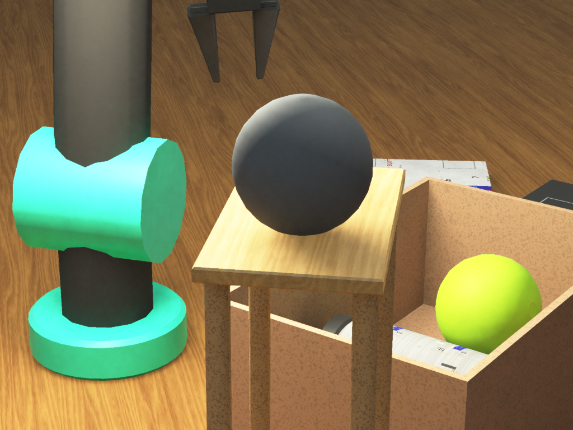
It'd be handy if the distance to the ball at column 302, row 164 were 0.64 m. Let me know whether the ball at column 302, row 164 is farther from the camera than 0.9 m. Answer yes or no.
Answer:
No
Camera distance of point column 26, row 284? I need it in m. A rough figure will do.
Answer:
1.22
